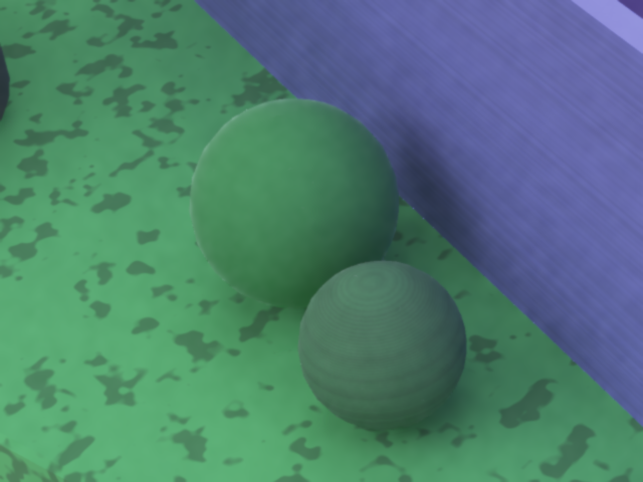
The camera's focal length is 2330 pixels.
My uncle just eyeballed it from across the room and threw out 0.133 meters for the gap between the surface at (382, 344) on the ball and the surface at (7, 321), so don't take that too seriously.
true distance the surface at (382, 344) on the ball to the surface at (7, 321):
0.134 meters.
